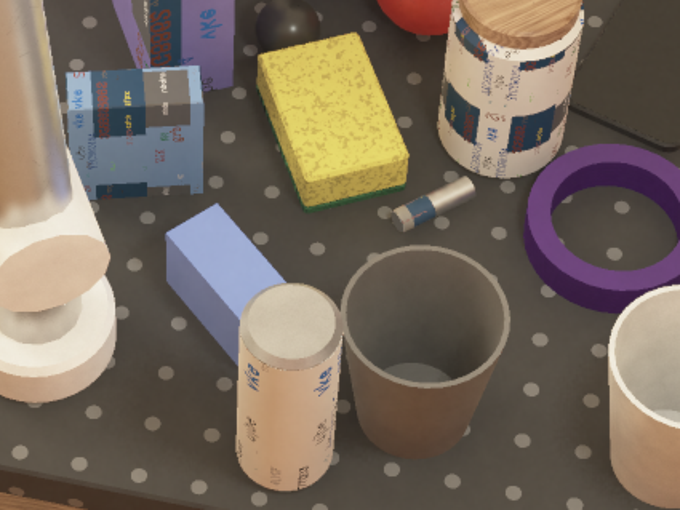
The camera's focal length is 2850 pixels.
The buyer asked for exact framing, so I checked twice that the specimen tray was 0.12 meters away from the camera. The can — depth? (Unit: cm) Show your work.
Real size ~ 5.1 cm
Opposite edges: (239, 385), (337, 388)
Size in the image = sqrt((337 - 239)**2 + (388 - 385)**2) = 98 px
Depth = focal length * real size / size in the image = 2850 * 5.1 / 98 = 148.3 cm
